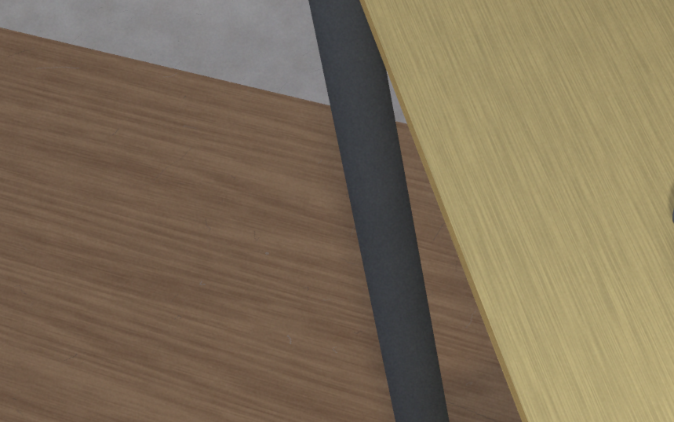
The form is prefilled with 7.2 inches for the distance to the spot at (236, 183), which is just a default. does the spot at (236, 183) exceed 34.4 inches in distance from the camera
Yes
